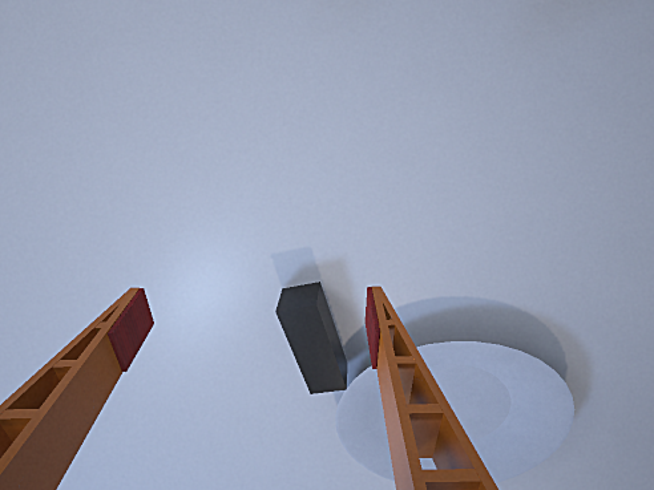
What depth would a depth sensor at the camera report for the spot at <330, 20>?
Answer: Estimated at 7.3 in.
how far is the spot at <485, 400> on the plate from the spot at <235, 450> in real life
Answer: Approximately 9.7 in.
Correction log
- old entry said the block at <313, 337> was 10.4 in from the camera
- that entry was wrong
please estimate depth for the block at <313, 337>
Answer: Estimated at 10 in.
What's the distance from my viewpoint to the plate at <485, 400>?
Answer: The plate at <485, 400> sits about 12 in away.
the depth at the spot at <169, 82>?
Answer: The spot at <169, 82> sits about 8 in away.
